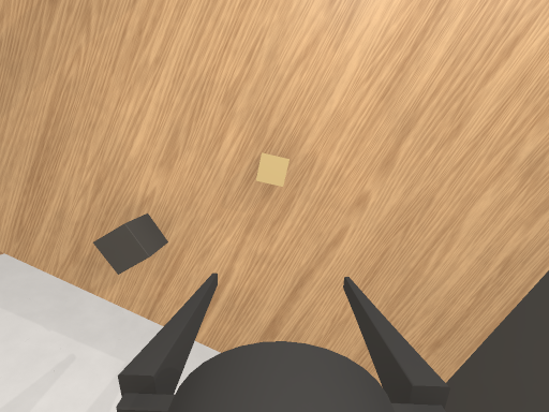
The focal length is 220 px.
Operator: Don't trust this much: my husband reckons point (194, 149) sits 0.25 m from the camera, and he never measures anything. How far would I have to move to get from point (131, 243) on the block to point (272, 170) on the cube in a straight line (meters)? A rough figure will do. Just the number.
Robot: 0.17
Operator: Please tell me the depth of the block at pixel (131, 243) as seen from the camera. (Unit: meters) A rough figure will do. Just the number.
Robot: 0.24
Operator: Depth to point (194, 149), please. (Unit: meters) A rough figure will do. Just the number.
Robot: 0.26
